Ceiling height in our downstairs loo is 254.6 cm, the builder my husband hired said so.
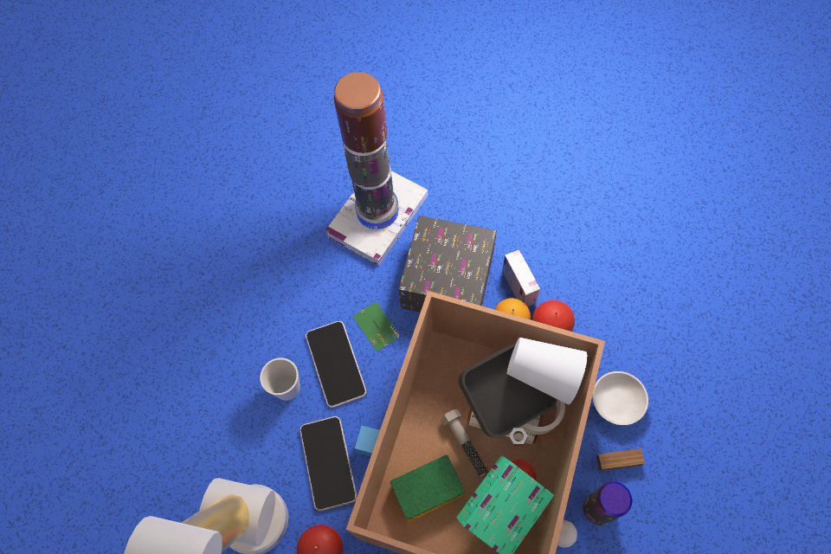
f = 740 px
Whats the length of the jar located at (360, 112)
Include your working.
Depth ≈ 117.8 cm
Opposite edges: (353, 73), (369, 152)
Apparent size = √((369 − 353)² + (152 − 73)²) = 81 px
Real size = depth × apparent size / focal length = 117.8 × 81 / 740 = 12.9 cm
